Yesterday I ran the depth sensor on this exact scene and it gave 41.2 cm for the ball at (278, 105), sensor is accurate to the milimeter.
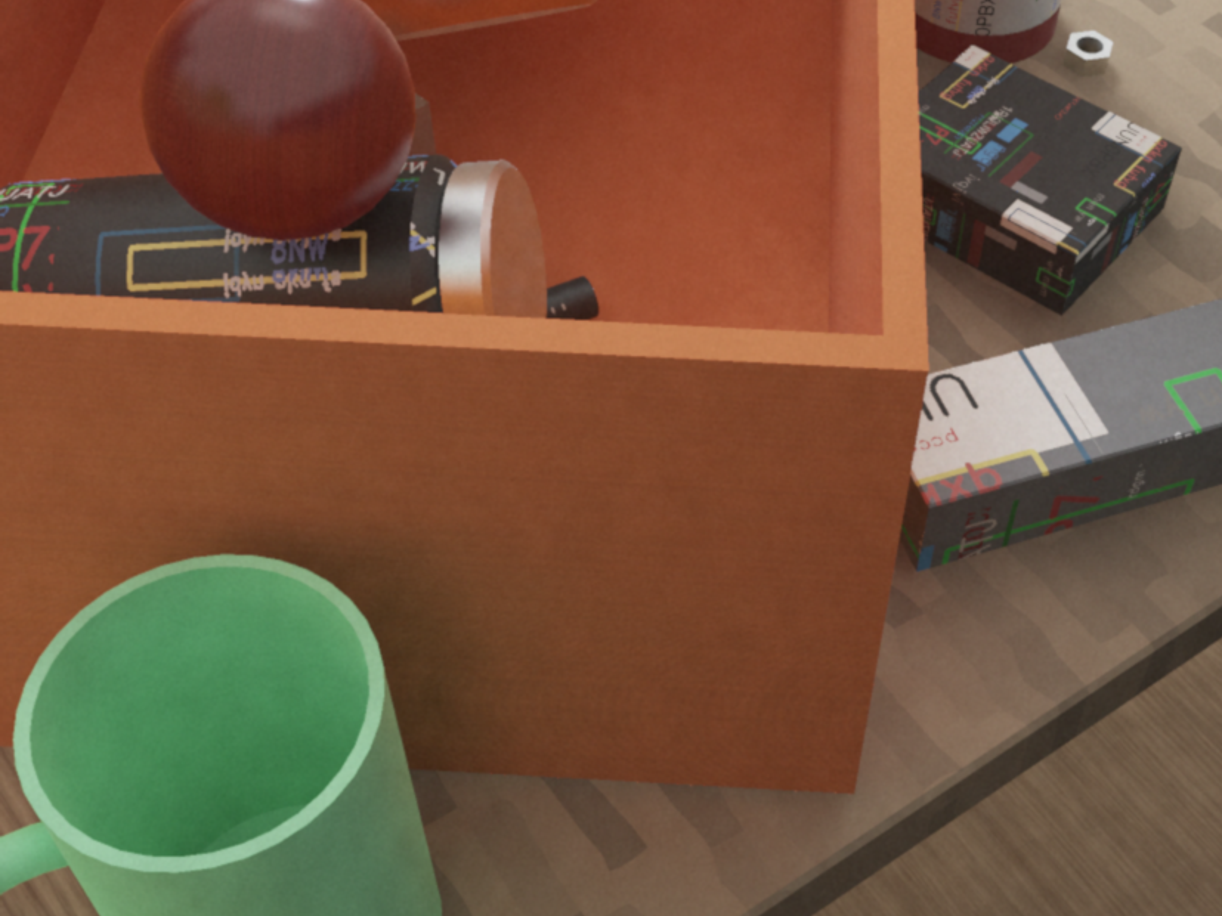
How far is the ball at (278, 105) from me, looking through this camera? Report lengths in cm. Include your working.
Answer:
Distance = 41.2 cm (your figure)
No estimate is needed, so the answer is 41.2 cm.
